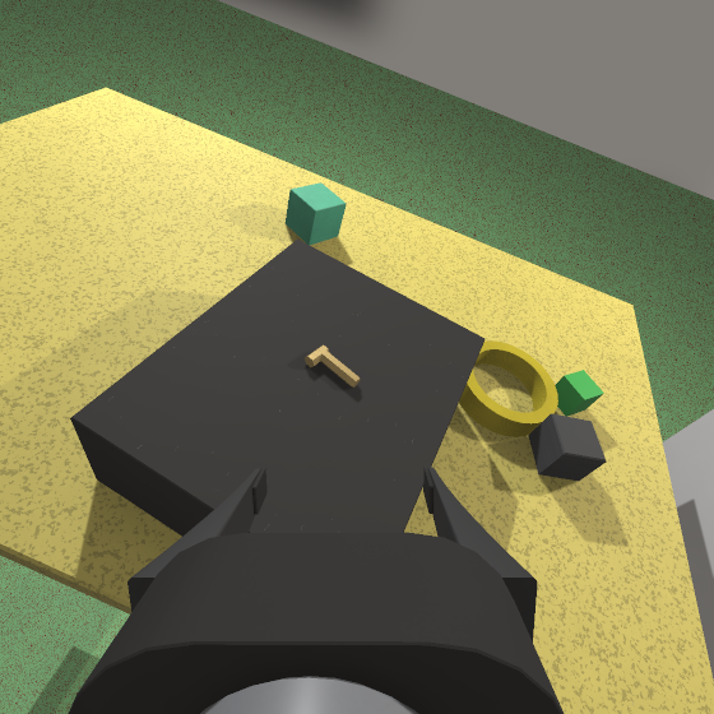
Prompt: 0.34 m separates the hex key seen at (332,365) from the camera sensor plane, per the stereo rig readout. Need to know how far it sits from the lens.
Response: According to the information above, 0.34 m.

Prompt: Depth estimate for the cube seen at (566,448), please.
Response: The camera is 0.413 m from the cube seen at (566,448).

